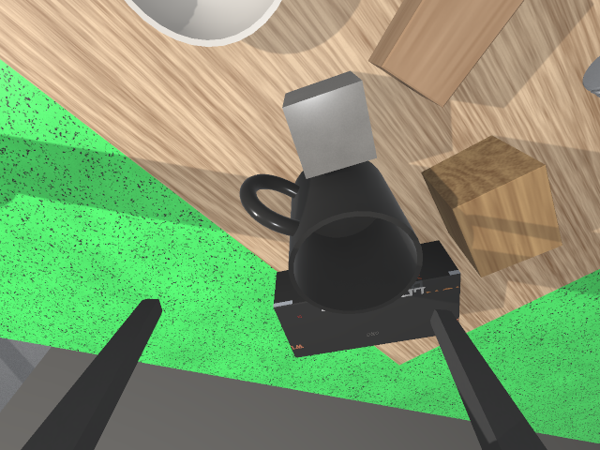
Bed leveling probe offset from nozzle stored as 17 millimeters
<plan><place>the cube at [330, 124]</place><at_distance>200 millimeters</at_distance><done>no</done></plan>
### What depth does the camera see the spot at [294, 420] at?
585 millimeters

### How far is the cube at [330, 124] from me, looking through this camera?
166 millimeters

